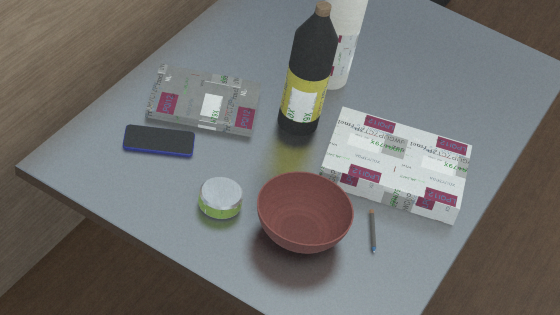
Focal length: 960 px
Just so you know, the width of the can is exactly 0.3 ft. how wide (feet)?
0.3 ft
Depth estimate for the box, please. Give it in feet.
approx. 7 ft
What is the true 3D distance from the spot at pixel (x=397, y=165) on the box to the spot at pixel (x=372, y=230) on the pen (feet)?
approx. 0.6 ft
